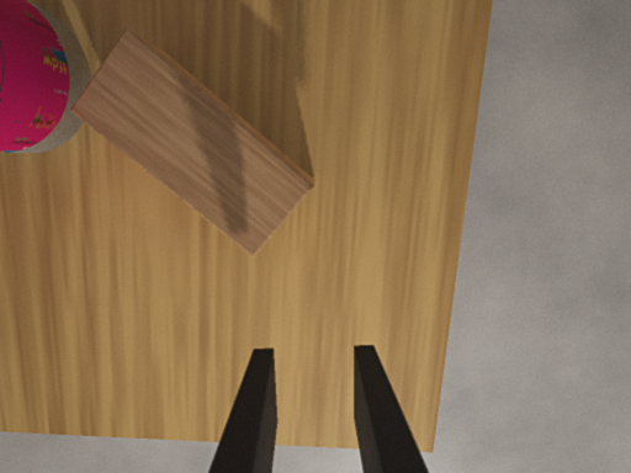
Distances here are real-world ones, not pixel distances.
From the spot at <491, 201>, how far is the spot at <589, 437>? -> 5.3 inches.
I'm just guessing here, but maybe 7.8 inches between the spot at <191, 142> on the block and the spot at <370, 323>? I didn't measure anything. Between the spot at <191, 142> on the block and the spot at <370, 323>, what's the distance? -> 4.4 inches.
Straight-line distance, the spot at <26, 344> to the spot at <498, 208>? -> 9 inches.
